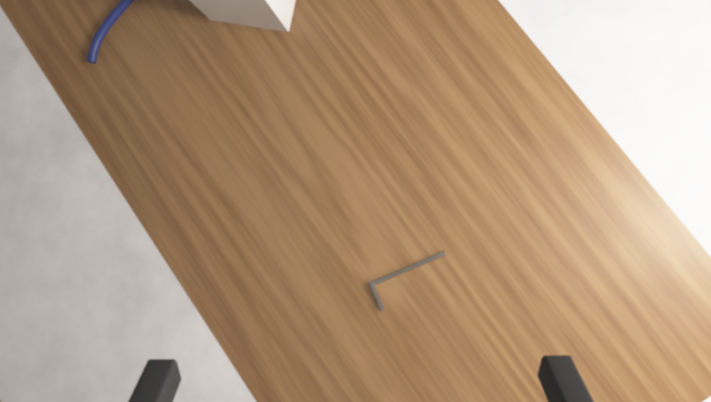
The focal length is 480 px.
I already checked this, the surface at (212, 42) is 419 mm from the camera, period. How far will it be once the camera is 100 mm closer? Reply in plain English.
It works out to 319 mm.
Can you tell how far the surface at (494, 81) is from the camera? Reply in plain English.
The depth is 383 mm.
